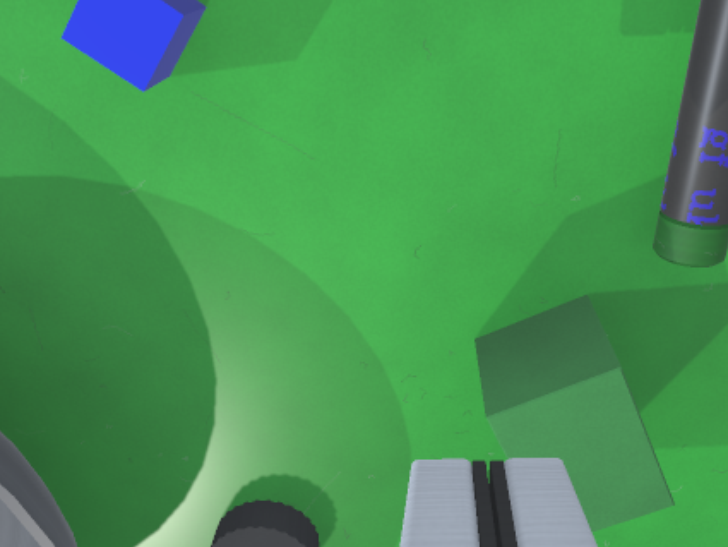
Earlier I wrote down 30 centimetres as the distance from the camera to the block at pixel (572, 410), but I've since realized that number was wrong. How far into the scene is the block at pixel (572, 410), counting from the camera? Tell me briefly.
The depth is 15.4 centimetres.
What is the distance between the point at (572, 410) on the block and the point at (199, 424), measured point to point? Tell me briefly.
About 10.6 centimetres.
